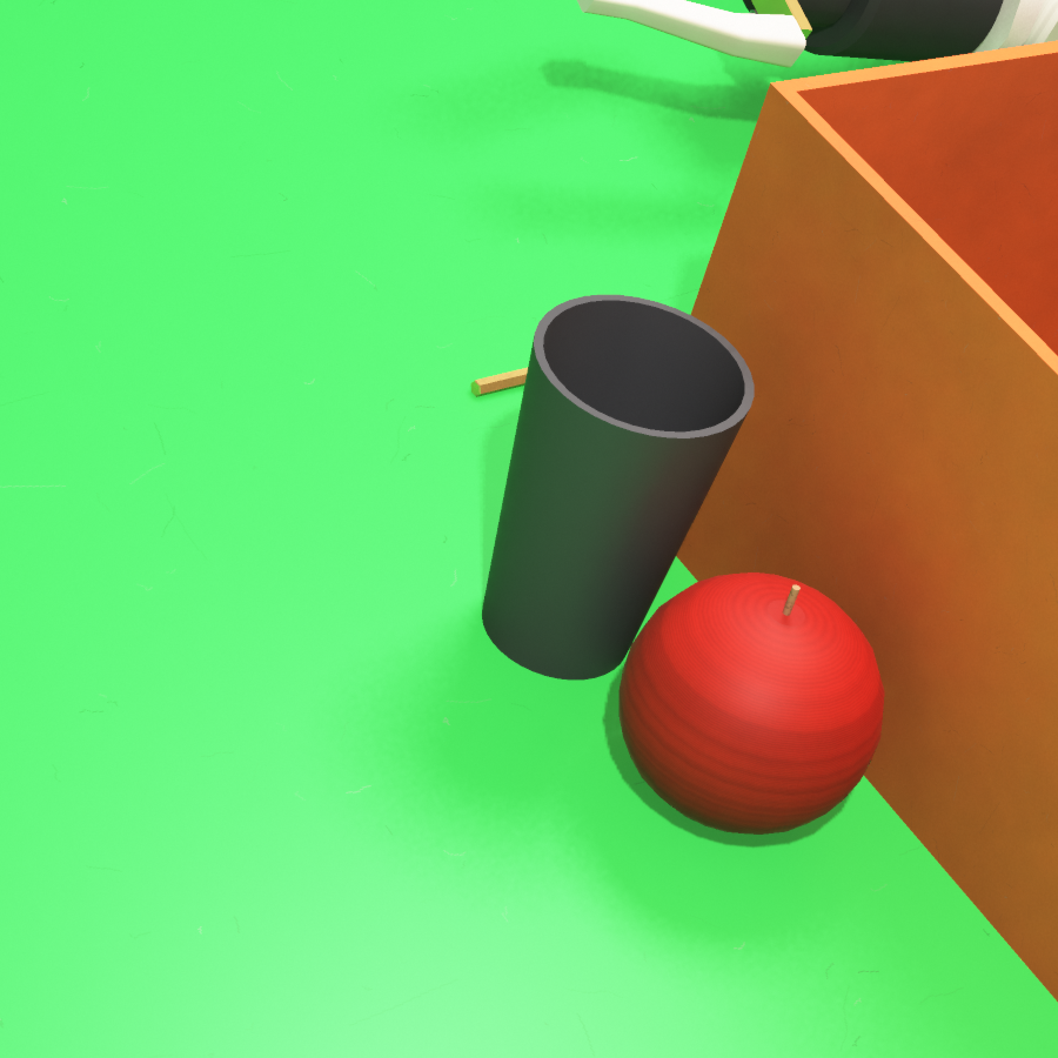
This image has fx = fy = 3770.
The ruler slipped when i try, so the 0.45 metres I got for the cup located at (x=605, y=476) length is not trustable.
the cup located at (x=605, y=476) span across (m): 0.06
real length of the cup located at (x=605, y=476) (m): 0.12
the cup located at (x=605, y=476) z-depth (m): 1.13
